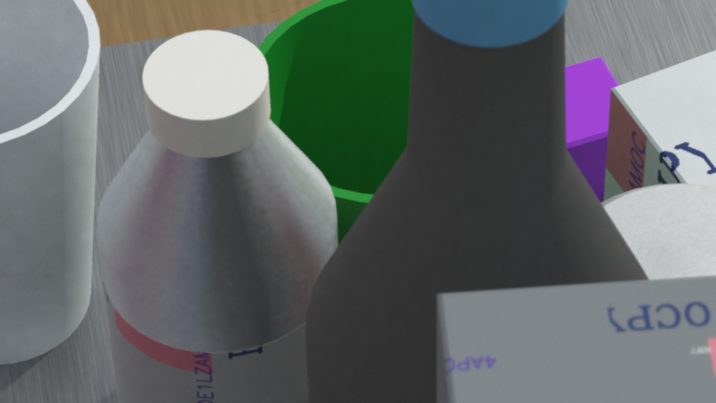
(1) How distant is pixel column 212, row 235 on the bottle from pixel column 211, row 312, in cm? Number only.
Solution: 2
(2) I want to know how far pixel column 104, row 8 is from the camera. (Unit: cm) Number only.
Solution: 225.3
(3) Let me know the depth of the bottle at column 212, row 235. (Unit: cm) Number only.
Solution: 73
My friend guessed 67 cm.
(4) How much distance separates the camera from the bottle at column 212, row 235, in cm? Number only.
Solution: 73
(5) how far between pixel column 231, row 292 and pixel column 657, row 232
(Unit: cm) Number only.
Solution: 10.6
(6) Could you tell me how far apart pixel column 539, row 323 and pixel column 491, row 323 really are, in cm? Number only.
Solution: 0.8
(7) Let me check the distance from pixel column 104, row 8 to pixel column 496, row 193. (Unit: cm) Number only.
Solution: 168.5
